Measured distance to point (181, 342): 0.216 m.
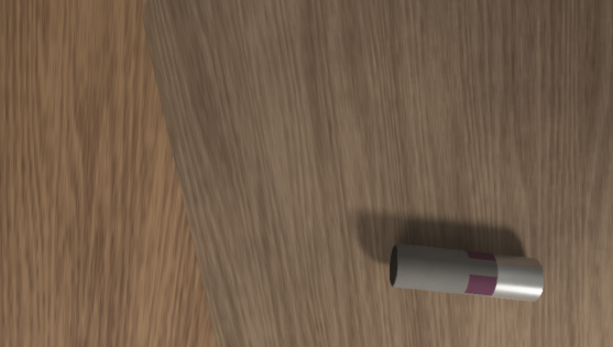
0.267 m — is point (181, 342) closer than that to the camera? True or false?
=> True
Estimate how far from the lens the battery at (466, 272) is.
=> 0.186 m
